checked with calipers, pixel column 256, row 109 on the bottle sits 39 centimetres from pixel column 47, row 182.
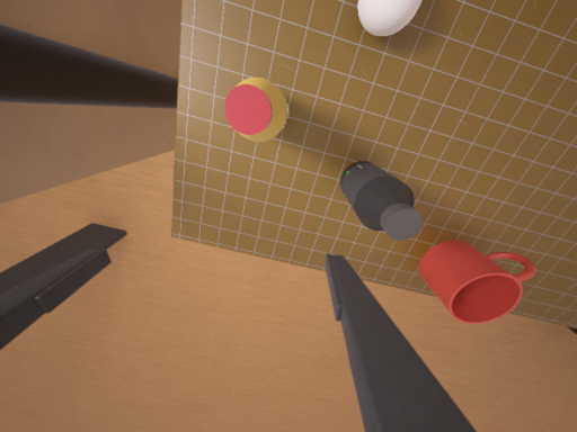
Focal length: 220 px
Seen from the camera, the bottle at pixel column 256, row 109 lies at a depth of 11.5 centimetres.
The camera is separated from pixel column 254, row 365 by 154.7 centimetres.
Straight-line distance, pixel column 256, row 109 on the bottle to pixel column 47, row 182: 39 centimetres.
